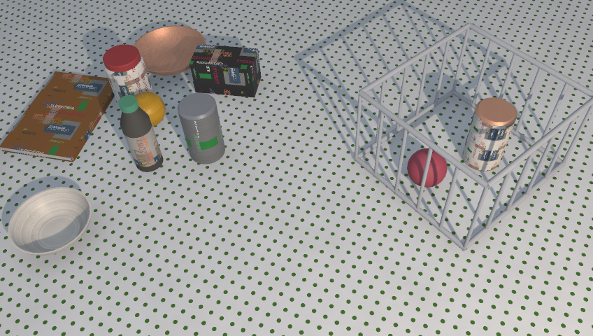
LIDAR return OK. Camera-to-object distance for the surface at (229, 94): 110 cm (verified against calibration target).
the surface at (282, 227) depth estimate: 89.8 cm
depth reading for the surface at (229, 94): 110 cm
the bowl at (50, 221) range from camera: 91.8 cm
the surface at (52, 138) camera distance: 102.9 cm
